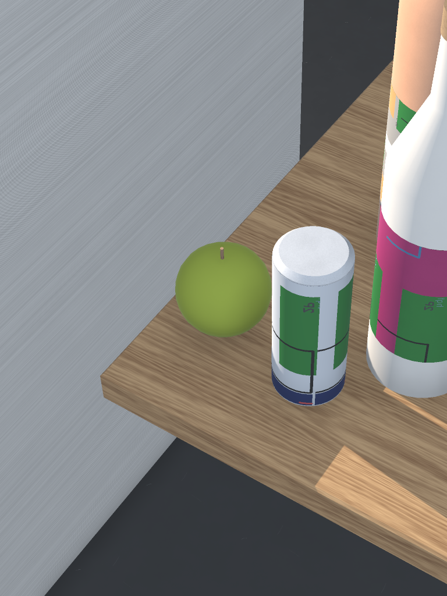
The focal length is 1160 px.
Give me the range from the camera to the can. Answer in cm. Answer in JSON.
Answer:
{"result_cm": 74.8}
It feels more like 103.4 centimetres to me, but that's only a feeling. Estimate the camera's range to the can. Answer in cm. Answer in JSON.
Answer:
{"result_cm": 74.8}
